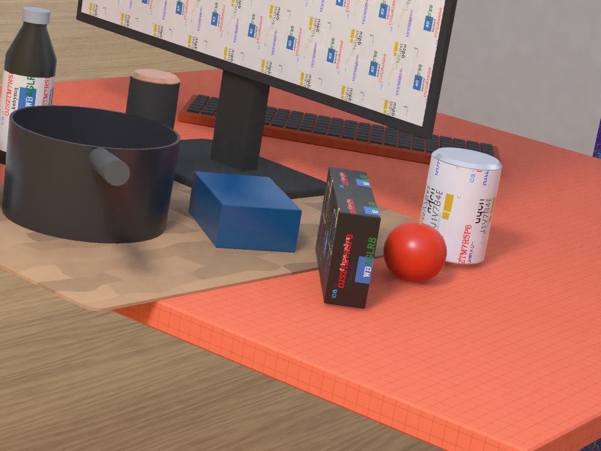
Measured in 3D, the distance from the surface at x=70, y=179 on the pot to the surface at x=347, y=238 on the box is 0.27 meters.
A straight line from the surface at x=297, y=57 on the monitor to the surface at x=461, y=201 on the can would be 0.27 meters long.
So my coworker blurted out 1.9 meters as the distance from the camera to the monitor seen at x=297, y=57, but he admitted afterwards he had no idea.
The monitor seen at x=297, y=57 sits 1.76 meters from the camera.
